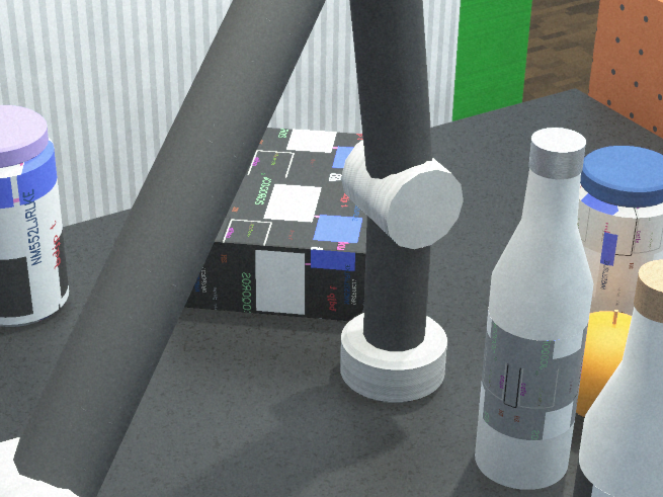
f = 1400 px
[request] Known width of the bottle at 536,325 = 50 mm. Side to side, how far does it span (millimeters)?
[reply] 50 mm
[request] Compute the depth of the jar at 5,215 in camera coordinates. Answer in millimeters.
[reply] 837 mm
